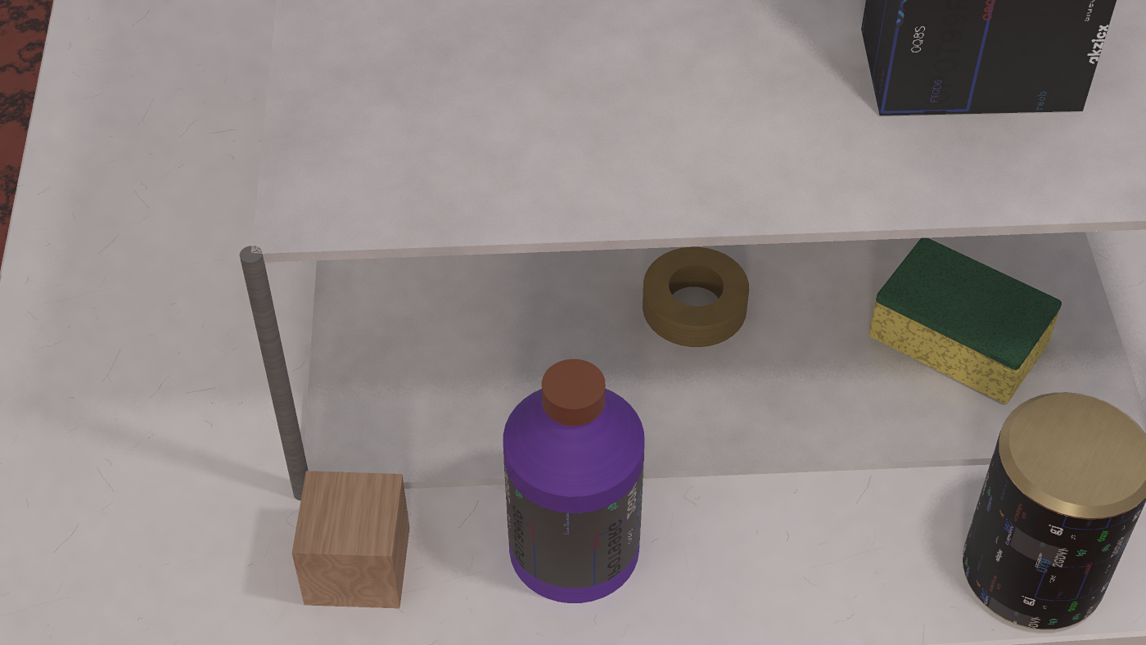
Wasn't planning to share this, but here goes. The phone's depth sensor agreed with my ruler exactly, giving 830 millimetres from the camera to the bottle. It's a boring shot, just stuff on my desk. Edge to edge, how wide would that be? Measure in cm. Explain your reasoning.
Distance from the camera: about 83.0 cm (from the question)
Edges: (505, 481), (642, 481)
Apparent size = 642 - 505 = 137 px
Focal length: about 1700 px
Actual size = distance from the camera * apparent size / focal length = 83.0 * 137 / 1700 = 6.7 cm
